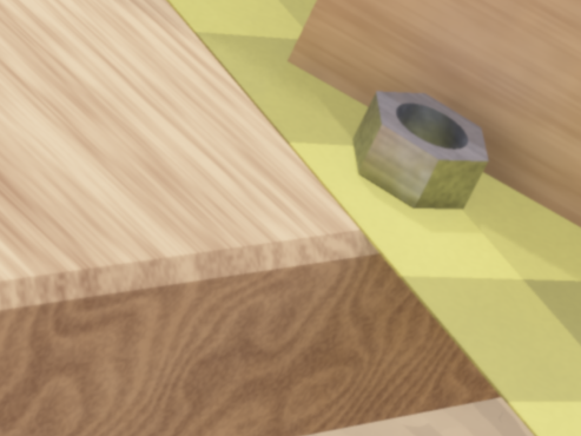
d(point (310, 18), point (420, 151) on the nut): 3cm.
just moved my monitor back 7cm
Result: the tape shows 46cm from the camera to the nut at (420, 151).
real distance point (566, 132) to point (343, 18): 3cm.
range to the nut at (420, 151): 46cm.
